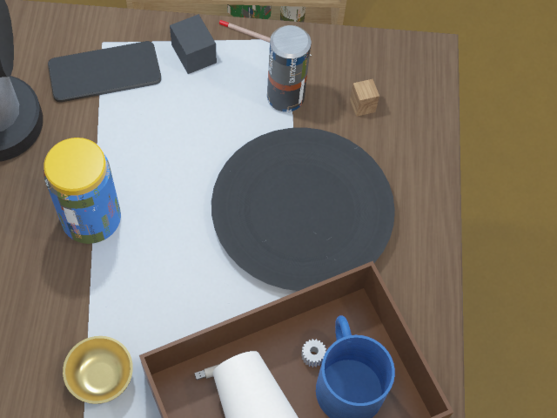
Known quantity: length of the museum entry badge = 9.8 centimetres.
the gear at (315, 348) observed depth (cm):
113.4
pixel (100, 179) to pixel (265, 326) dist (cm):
27.2
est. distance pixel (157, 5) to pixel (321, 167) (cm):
138.6
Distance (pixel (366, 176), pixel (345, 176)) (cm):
2.9
